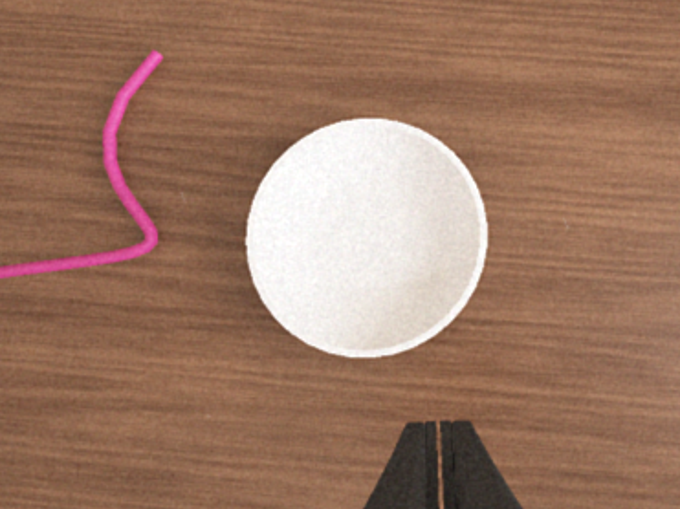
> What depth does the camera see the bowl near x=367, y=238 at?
Depth: 24.4cm.
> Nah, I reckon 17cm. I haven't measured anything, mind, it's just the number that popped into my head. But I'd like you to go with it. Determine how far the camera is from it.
Estimated at 24.4cm.
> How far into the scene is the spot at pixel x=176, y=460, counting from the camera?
Estimated at 25.8cm.
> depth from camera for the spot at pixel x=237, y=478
Somewhere near 25.1cm.
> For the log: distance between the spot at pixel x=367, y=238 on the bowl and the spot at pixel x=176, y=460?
14.3cm or so.
